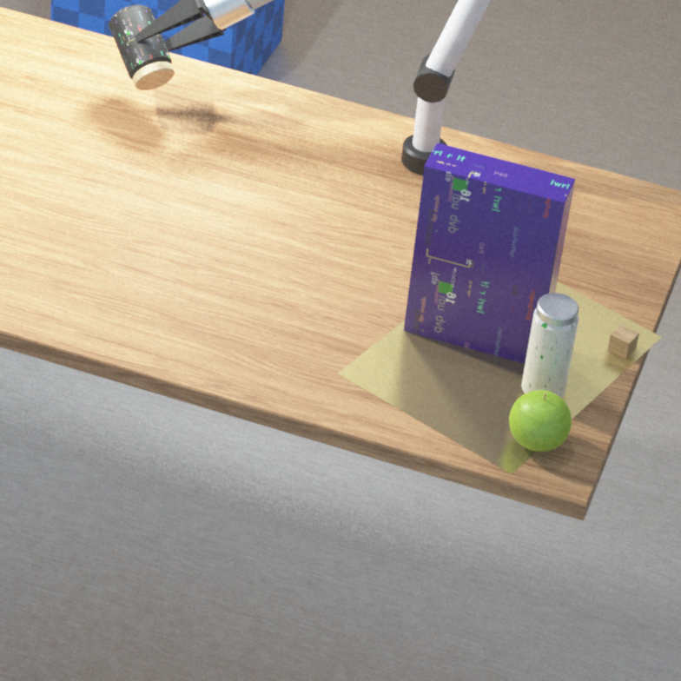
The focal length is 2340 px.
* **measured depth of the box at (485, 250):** 3.12 m
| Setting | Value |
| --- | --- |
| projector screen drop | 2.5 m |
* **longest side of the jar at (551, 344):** 0.13 m
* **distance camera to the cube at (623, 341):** 3.23 m
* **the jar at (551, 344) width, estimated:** 0.06 m
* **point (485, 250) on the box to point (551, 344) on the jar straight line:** 0.15 m
